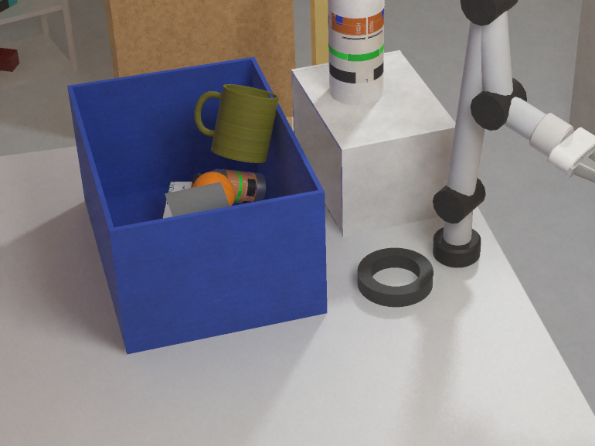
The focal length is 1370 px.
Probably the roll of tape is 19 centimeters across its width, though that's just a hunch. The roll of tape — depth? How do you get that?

True size ~ 11.4 cm
Opposite edges: (357, 277), (433, 277)
Size in pixels = 433 - 357 = 76 px
Depth = focal length * true size / size in pixels = 1370 * 11.4 / 76 = 205.5 cm
